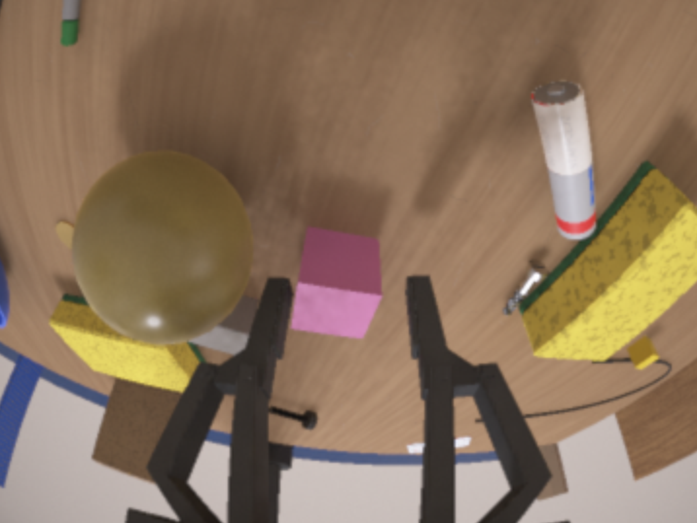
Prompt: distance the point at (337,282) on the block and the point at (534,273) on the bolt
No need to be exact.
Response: around 10 cm

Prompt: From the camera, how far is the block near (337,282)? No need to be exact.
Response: around 13 cm

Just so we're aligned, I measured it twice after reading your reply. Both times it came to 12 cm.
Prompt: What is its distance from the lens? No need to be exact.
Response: 12 cm

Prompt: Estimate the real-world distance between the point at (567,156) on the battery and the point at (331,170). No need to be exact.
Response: around 8 cm

